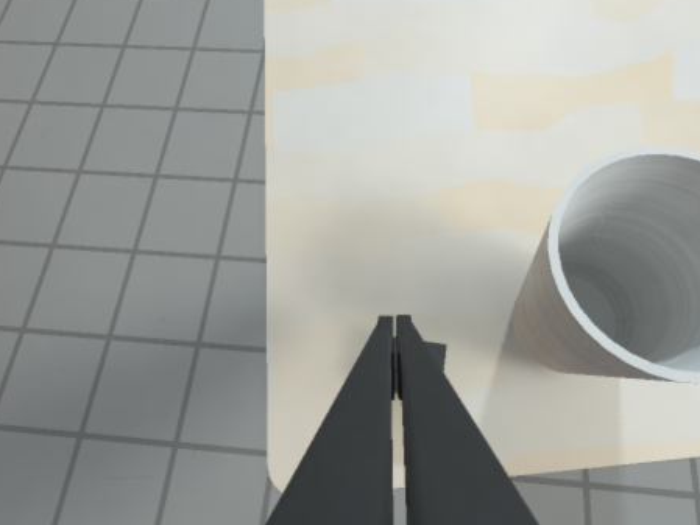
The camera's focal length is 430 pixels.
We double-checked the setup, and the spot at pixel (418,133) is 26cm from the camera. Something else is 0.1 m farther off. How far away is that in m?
0.36
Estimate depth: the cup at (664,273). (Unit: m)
0.168
